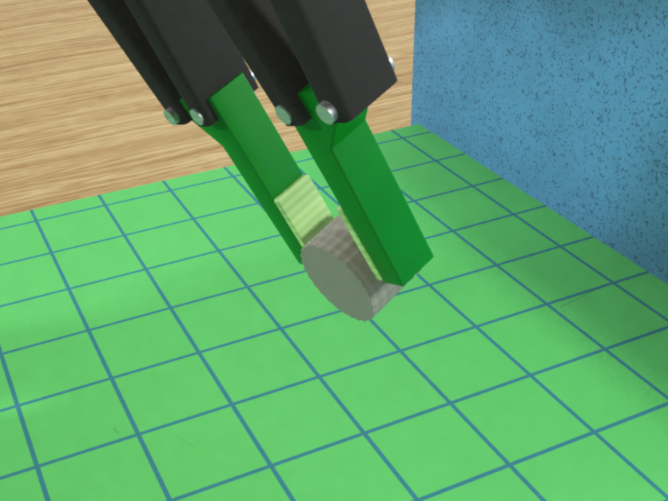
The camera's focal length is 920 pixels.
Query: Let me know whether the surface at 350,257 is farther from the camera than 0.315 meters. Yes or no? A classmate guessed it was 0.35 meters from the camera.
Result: no
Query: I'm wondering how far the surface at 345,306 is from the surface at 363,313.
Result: 0.007 meters
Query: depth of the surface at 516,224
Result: 0.574 meters
